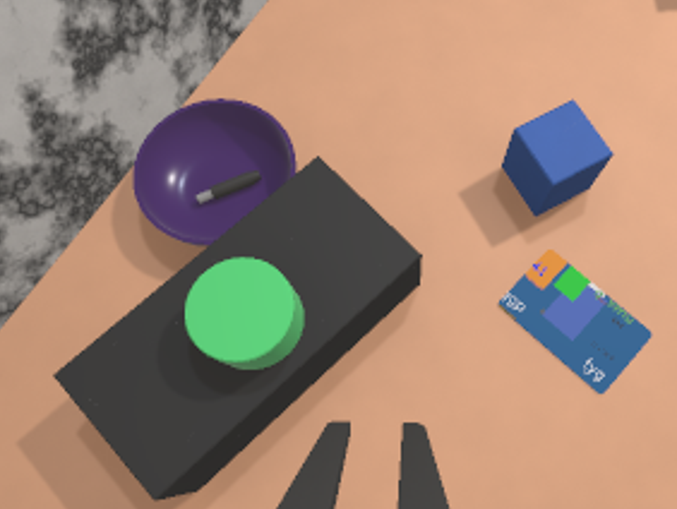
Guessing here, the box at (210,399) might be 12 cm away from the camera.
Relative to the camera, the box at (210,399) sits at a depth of 26 cm.
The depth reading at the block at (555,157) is 29 cm.
